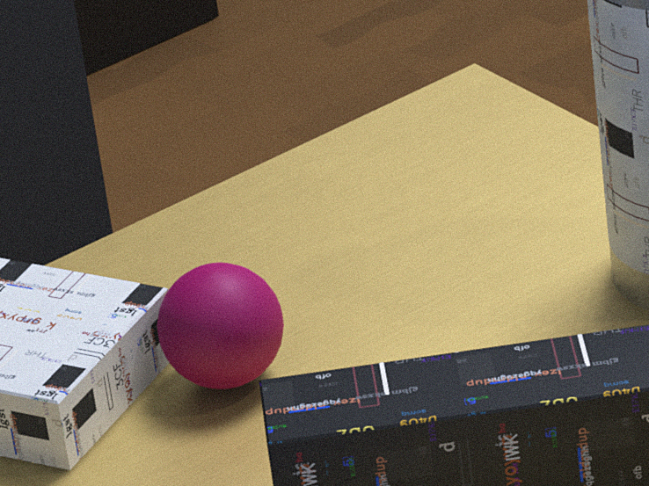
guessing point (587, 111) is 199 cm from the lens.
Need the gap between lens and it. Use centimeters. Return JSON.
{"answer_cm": 277.8}
